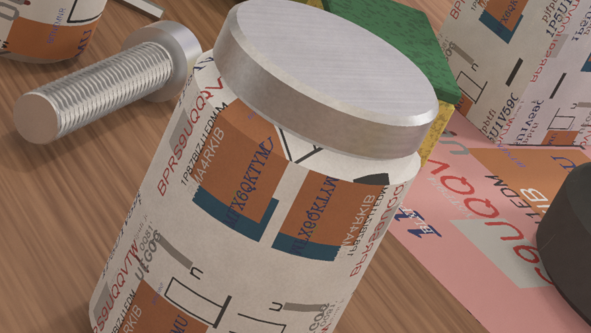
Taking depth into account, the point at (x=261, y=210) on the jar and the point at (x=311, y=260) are 2.2 cm apart.
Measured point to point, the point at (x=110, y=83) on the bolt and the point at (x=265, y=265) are 17 cm apart.
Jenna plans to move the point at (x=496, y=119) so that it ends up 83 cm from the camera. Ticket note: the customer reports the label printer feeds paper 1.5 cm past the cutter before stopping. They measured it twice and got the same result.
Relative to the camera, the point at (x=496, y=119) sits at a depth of 76.4 cm.
